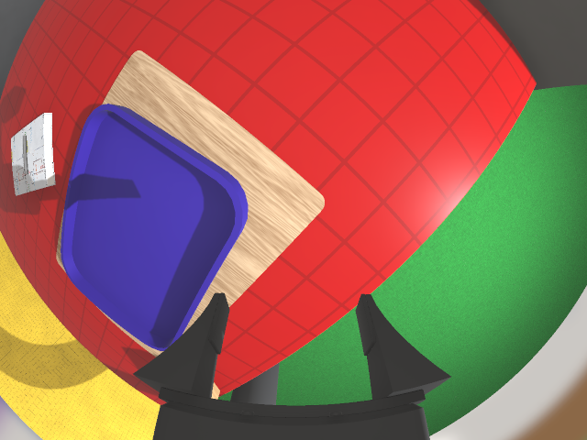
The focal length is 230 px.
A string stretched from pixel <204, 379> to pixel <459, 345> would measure 2.255 metres.
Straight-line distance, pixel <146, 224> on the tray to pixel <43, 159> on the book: 0.236 metres.
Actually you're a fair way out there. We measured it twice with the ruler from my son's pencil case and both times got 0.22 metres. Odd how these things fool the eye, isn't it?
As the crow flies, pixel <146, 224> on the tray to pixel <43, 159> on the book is 0.22 metres.
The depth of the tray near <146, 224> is 0.221 metres.
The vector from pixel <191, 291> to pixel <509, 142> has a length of 1.67 metres.
